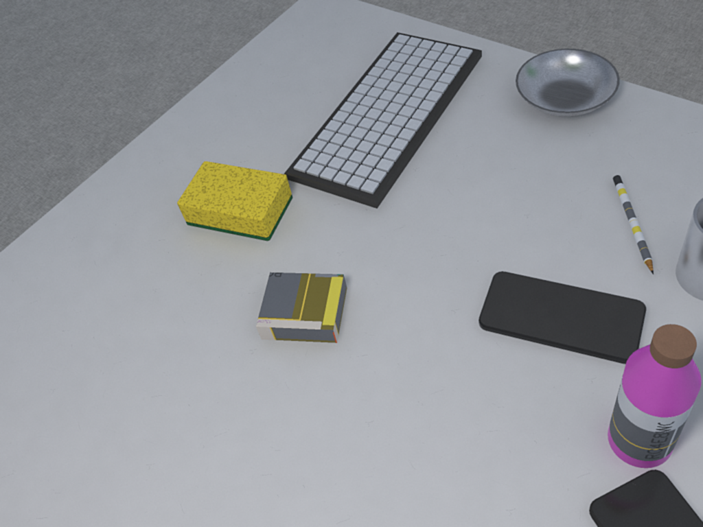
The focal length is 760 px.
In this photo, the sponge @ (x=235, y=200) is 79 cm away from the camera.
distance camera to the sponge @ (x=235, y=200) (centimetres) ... 79
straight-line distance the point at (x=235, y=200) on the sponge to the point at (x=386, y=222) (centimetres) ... 15.9
